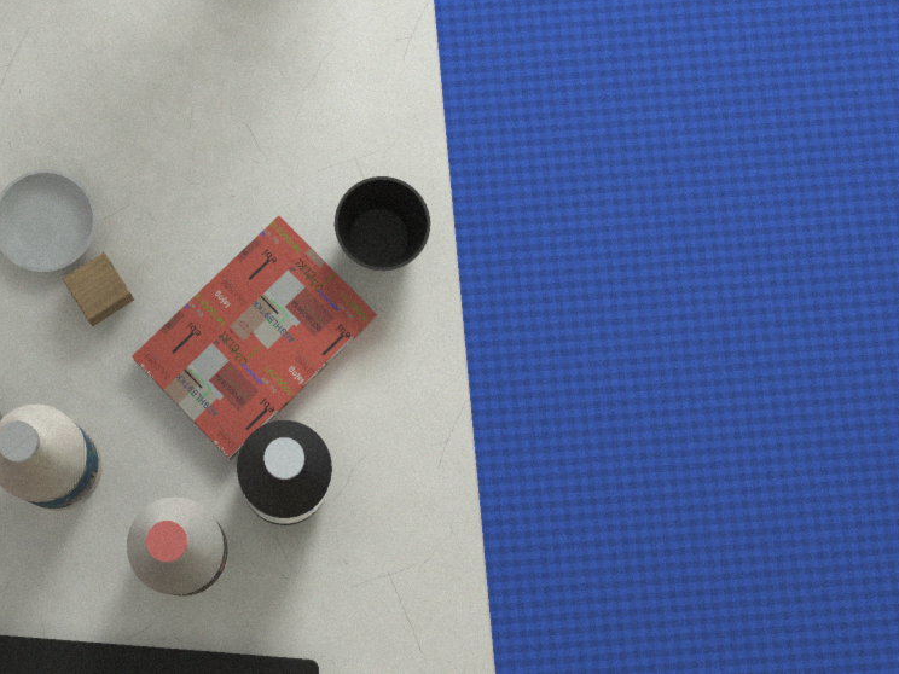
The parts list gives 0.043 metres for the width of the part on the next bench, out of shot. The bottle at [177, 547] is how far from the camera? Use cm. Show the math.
True span ≈ 8.2 cm
Opposite edges: (141, 512), (213, 585)
Span in the image = √((213 - 141)² + (585 - 512)²) = 103 px
Focal length ≈ 2130 px
Distance = focal length × true span / span in the image = 2130 × 8.2 / 103 = 169.6 cm
